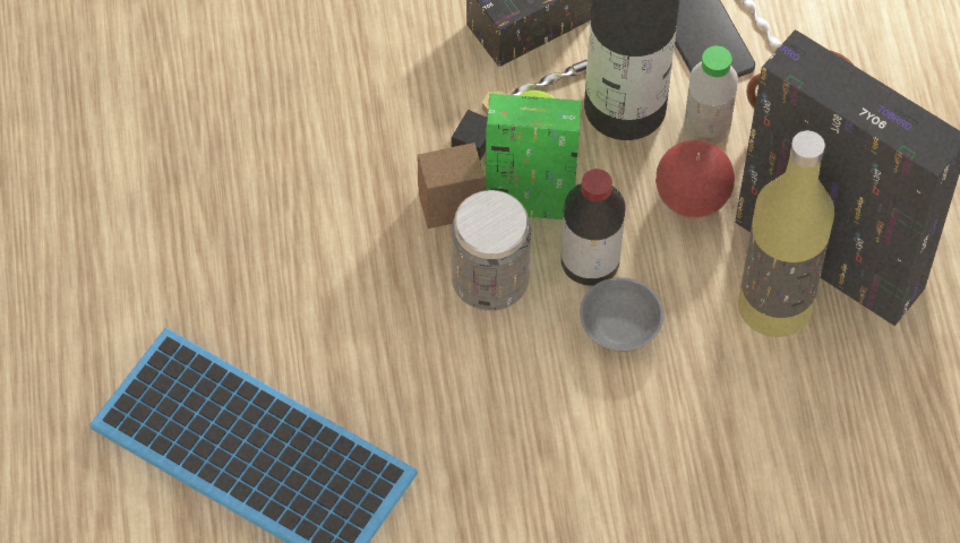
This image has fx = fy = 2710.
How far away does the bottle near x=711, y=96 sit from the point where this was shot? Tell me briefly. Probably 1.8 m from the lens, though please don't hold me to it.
The camera is 2.8 m from the bottle near x=711, y=96.

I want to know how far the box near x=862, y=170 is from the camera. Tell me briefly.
I'd estimate 2.6 m.

